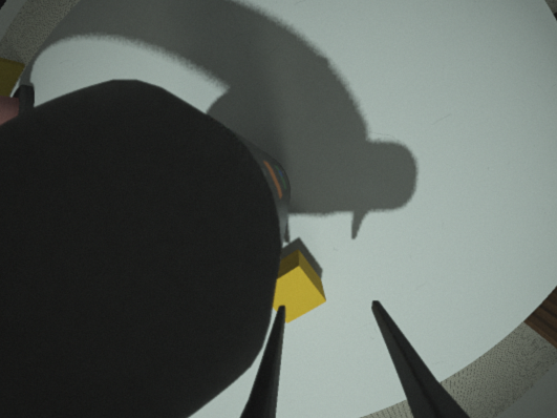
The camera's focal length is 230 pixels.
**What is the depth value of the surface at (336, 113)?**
It's roughly 14.5 cm from the lens.

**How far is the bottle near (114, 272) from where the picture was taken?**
Estimated at 1.2 cm.

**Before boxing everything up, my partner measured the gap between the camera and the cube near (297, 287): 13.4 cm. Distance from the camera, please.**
Based on your figure, 13.4 cm.

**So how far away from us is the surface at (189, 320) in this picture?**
The depth is 1.7 cm.

